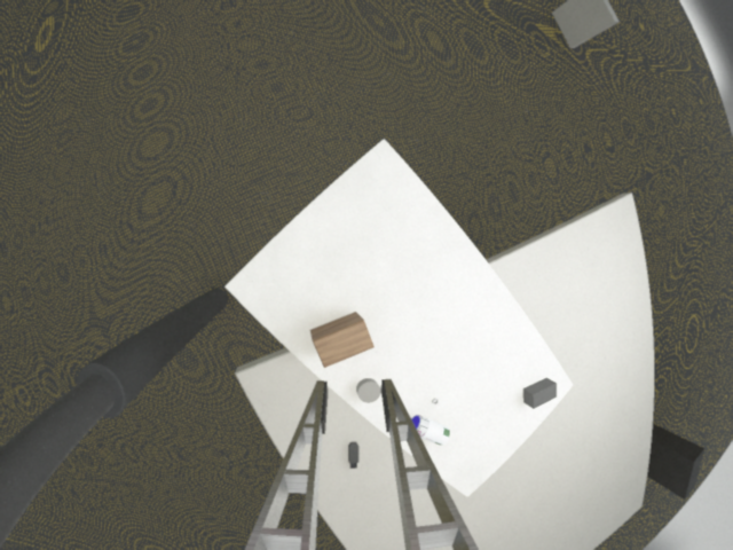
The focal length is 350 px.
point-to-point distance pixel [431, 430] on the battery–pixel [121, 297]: 1.324 m
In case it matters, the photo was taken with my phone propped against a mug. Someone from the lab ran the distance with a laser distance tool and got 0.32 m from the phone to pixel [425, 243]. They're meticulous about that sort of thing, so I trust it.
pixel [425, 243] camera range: 0.32 m
